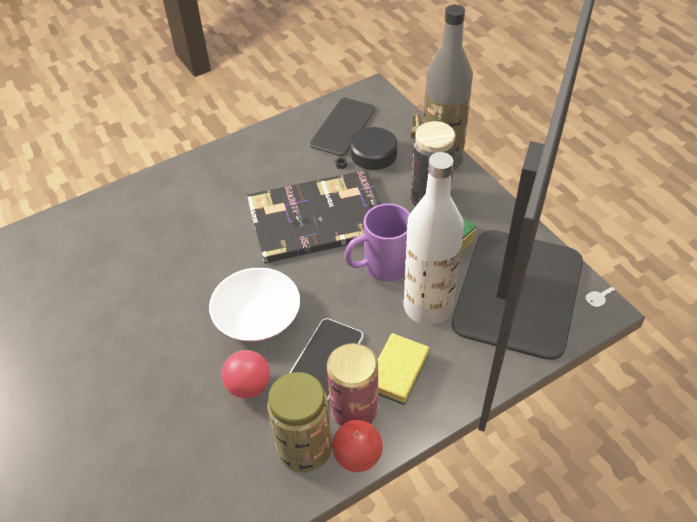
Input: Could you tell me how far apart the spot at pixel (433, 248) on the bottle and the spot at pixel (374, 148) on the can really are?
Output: I get 393 mm.
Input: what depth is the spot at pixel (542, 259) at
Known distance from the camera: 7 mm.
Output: It looks closer to 1216 mm, so I'd double-check that 7 mm.
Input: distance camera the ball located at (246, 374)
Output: Somewhere near 1035 mm.
